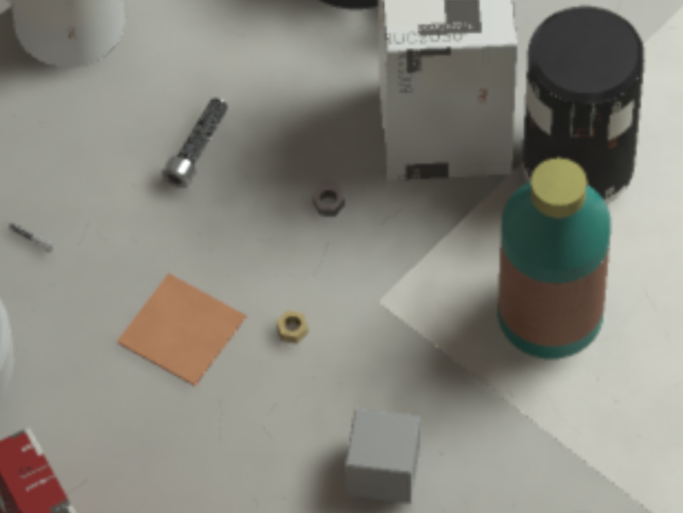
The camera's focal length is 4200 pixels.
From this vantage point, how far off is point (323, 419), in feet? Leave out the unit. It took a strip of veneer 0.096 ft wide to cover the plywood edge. 7.8
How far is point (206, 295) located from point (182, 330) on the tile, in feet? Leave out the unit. 0.1
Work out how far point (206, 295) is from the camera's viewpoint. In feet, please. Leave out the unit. 7.9
